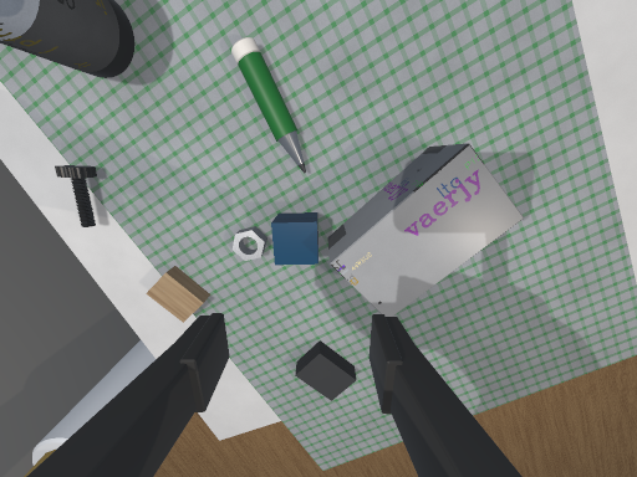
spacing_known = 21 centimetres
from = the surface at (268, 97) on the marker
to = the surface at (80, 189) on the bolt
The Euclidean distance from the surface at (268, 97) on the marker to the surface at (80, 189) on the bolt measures 21 centimetres.
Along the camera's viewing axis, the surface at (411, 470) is 150.2 centimetres out.
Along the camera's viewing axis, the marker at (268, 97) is 22.6 centimetres out.
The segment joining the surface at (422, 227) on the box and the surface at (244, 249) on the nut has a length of 18.4 centimetres.
